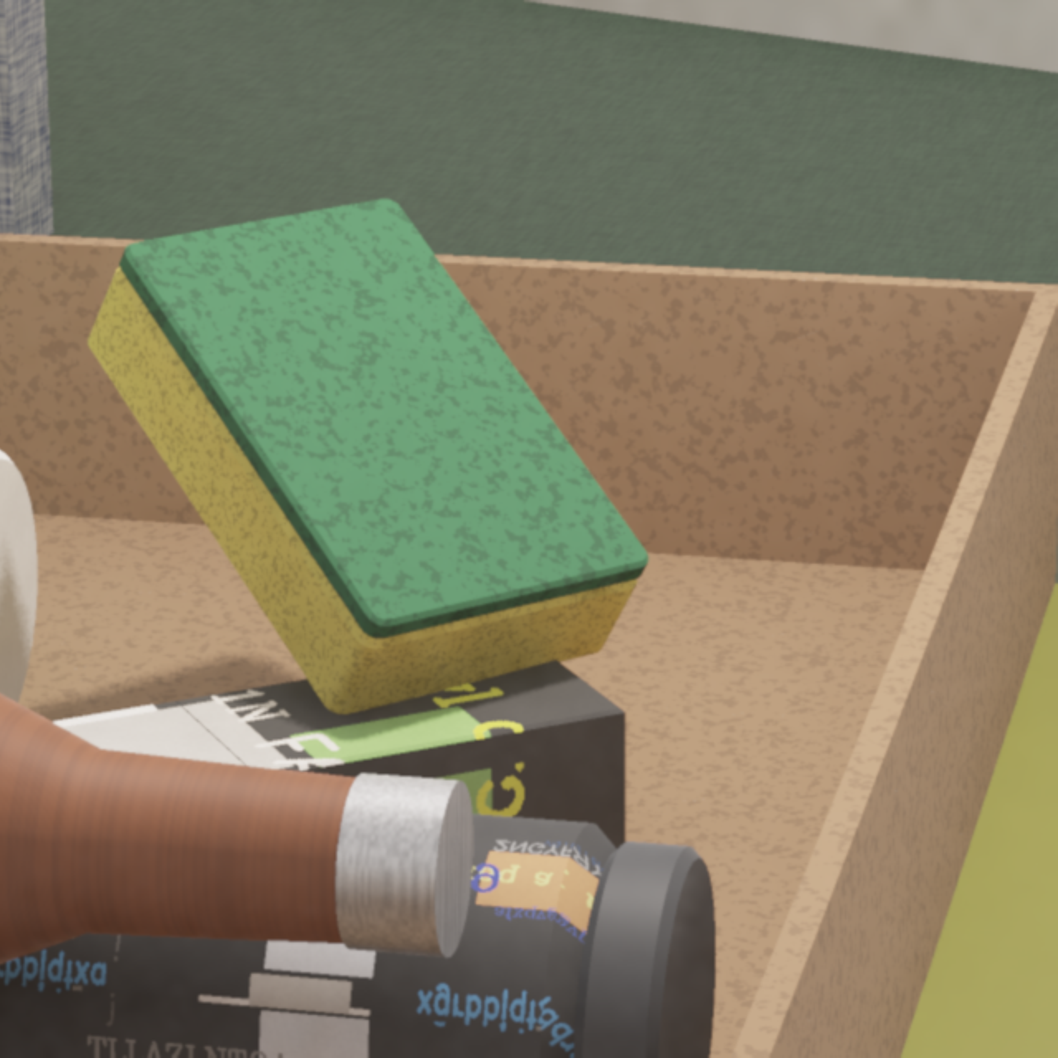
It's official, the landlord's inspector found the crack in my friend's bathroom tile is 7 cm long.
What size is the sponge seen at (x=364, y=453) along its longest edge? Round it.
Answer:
12 cm
